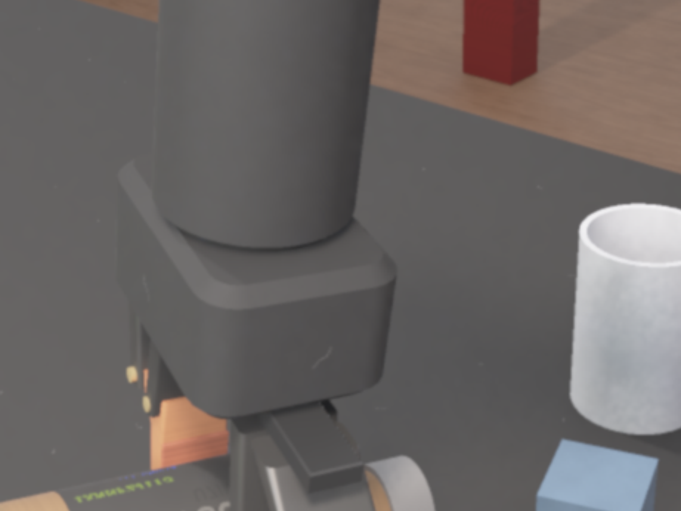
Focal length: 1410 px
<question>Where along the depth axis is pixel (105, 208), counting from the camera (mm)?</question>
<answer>927</answer>
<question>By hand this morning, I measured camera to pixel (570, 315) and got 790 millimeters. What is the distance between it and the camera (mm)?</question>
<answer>790</answer>
